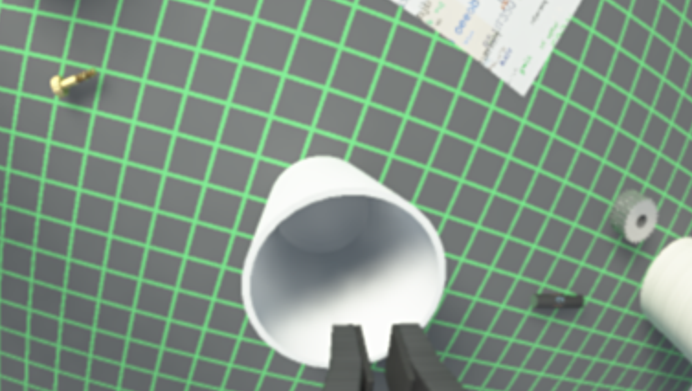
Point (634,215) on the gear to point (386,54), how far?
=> 201 mm
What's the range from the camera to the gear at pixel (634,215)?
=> 315 mm
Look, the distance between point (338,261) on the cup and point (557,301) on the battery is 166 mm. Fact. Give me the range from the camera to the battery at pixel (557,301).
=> 338 mm
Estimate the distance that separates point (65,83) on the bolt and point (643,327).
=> 462 mm
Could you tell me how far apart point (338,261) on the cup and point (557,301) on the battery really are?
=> 166 mm
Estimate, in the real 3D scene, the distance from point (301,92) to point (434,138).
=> 81 mm
